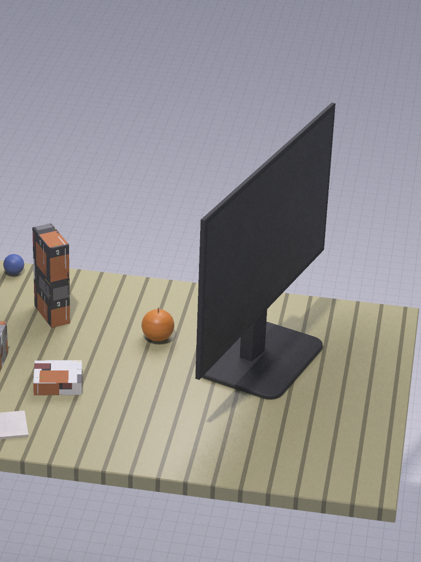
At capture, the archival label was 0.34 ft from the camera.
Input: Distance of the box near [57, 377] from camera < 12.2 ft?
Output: Yes
